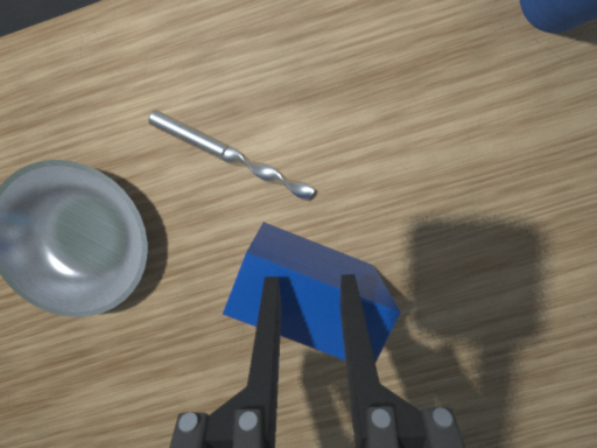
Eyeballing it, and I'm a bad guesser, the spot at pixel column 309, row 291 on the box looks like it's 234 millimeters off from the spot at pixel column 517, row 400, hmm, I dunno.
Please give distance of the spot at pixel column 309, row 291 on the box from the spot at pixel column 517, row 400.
173 millimeters
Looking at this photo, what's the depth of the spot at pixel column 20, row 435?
240 millimeters
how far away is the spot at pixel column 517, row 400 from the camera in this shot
229 millimeters
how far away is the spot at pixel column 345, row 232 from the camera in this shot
210 millimeters
